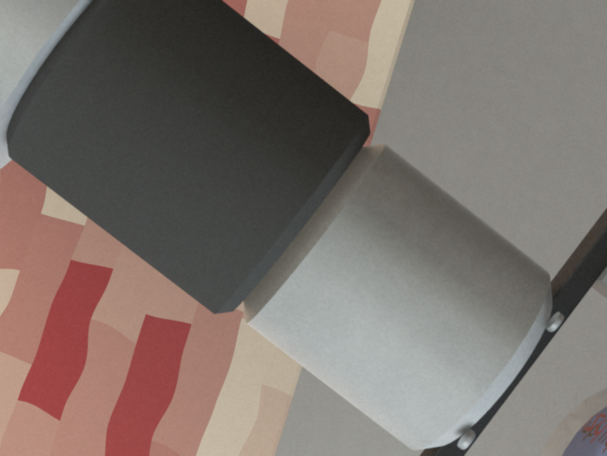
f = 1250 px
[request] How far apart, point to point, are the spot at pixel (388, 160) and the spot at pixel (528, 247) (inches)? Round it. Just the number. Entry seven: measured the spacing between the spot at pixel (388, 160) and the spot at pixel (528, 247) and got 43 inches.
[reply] 43
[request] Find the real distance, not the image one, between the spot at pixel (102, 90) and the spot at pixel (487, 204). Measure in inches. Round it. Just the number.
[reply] 44
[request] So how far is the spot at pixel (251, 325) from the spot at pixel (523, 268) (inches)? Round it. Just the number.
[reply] 2
